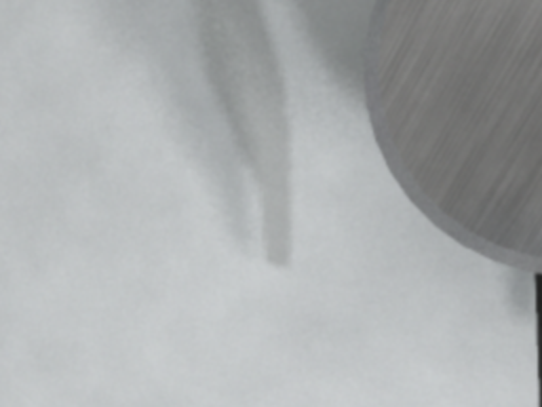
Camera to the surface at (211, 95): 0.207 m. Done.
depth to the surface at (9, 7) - 0.226 m
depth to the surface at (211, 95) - 0.207 m
